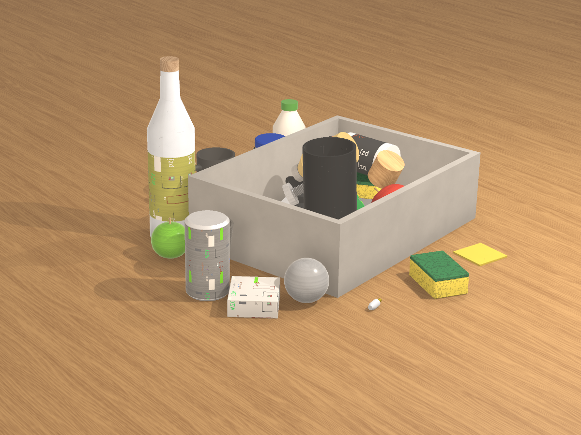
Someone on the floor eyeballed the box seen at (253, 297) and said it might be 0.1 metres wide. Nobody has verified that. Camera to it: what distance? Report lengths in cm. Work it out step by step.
Real size ≈ 7.4 cm
Edges: (228, 296), (279, 298)
Apparent size = √((279 − 228)² + (298 − 296)²) = 51 px
Focal length ≈ 1280 px
Distance from the camera = focal length × real size ÷ apparent size = 1280 × 7.4 ÷ 51 = 185.7 cm
